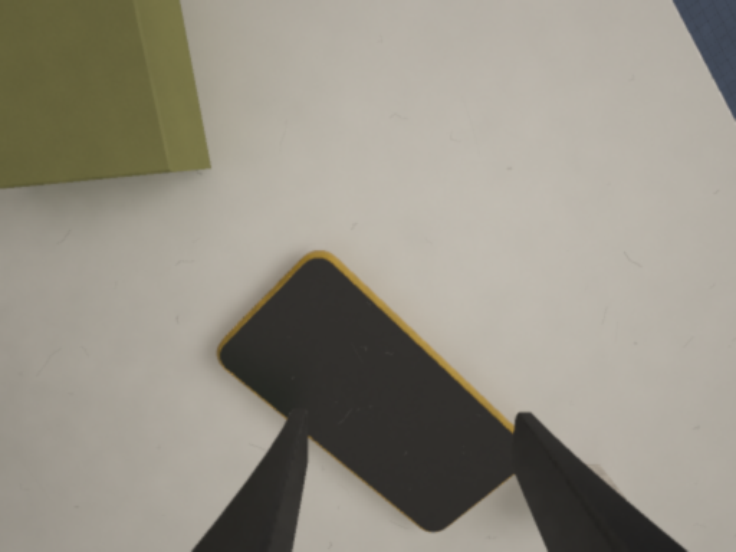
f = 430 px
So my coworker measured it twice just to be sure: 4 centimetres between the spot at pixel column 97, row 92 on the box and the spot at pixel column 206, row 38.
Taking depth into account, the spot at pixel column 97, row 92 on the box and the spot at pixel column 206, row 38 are 4 centimetres apart.
